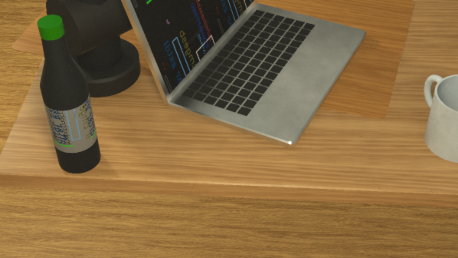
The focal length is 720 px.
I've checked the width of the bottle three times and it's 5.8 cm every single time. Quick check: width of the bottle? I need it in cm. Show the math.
True size ≈ 5.8 cm (your figure)
There's nothing to calculate: the width is 5.8 cm.
